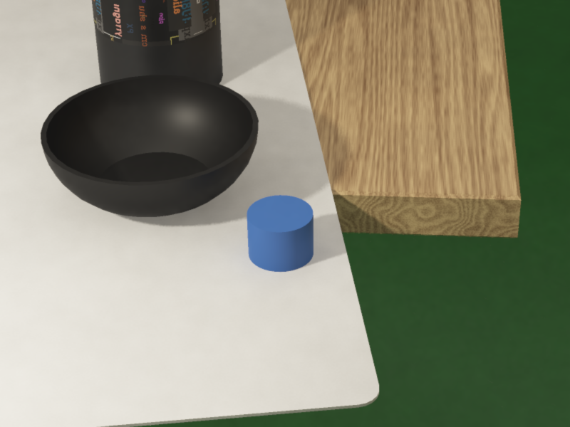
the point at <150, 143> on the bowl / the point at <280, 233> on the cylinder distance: 13.6 cm
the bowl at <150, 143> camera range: 77.3 cm
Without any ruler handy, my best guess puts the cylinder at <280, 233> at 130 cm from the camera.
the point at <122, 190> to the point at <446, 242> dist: 148.5 cm
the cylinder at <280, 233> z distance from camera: 66.9 cm
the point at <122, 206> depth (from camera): 69.2 cm
